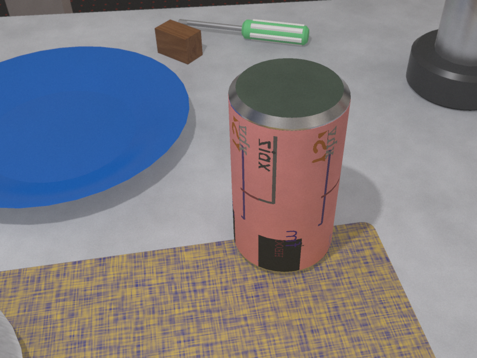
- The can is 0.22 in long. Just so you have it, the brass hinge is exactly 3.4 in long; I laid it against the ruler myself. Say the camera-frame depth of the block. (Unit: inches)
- 21.4 in.
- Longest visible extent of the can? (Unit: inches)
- I think there's been a mix-up: it looks like 5.2 in, not 0.22 in.
